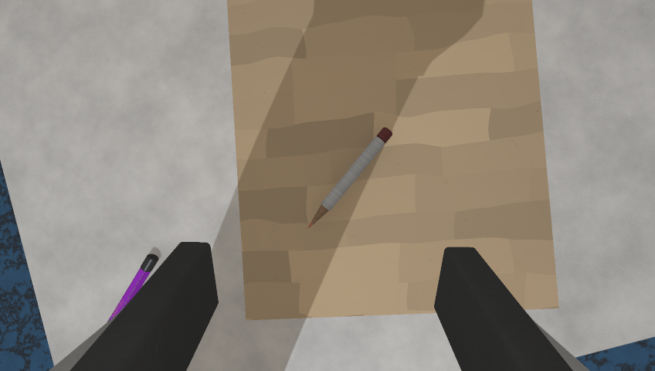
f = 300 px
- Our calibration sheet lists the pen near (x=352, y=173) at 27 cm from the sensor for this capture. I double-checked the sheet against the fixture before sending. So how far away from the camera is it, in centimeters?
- 27 cm.
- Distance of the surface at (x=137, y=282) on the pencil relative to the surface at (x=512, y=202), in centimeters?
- 35.3 cm.
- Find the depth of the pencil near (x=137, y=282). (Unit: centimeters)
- 28.4 cm.
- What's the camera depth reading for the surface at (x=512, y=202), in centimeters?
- 27 cm.
